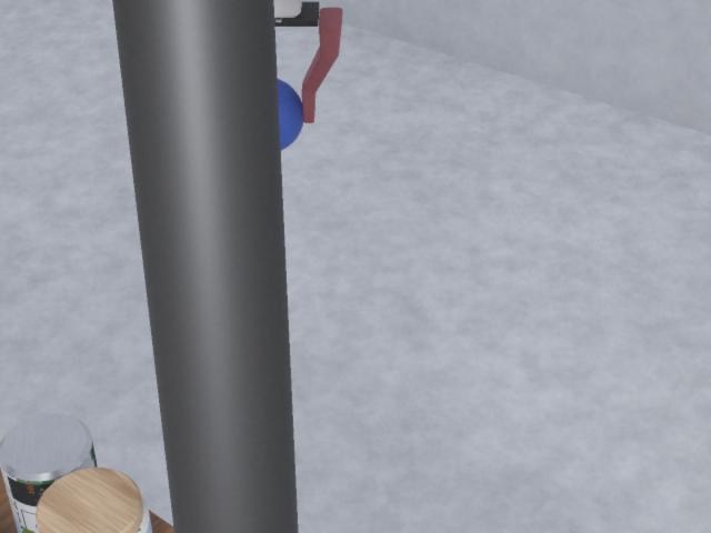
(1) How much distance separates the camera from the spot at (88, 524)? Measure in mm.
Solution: 891 millimetres
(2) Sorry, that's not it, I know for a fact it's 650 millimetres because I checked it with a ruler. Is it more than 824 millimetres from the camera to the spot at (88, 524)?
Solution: Nope
